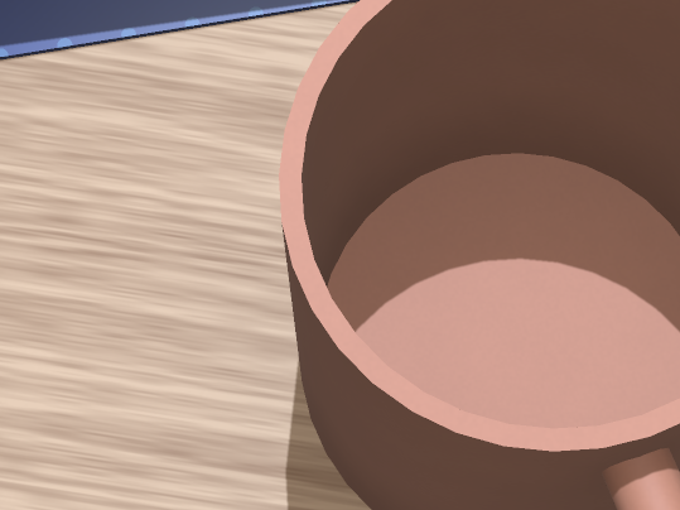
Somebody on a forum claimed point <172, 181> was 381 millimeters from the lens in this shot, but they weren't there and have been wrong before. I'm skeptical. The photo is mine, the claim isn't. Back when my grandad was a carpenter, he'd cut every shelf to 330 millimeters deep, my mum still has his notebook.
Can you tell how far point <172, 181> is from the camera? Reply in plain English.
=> Roughly 439 millimeters from the viewpoint.
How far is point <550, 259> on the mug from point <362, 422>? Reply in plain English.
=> The distance is about 78 millimeters.
